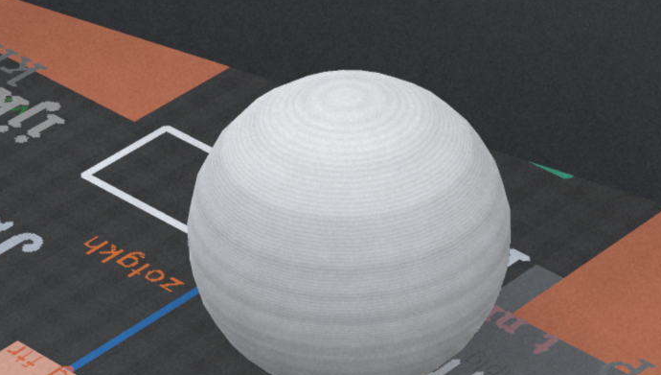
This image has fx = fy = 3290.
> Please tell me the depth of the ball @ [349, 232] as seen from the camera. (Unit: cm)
64.6 cm
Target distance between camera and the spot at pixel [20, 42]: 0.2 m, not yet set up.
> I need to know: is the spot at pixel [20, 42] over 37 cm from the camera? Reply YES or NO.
YES
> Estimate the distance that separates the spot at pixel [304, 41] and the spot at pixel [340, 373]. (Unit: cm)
13.9 cm
